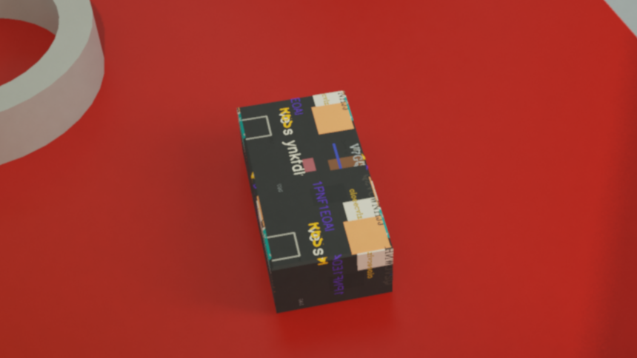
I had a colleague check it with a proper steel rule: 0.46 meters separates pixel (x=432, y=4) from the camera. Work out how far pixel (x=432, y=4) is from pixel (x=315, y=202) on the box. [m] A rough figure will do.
0.14 meters
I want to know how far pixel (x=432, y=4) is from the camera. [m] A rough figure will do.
0.46 meters
